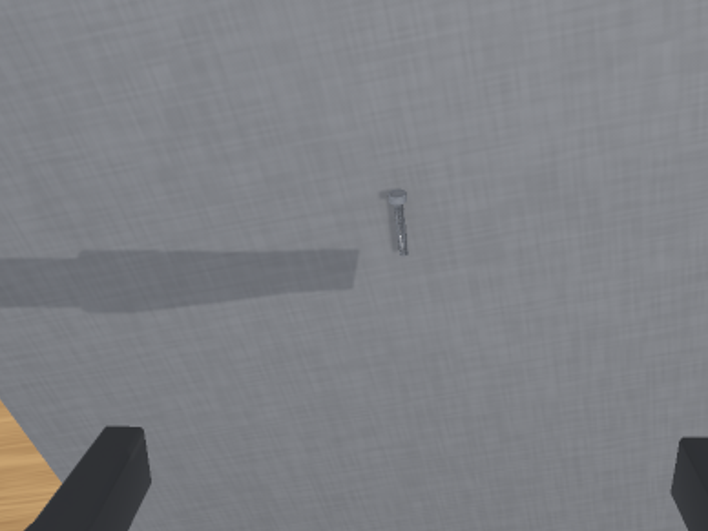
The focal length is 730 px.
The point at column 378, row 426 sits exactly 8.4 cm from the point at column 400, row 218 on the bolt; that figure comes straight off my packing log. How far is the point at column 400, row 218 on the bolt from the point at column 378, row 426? 8.4 cm.
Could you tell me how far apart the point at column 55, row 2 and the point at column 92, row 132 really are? 3.2 cm.
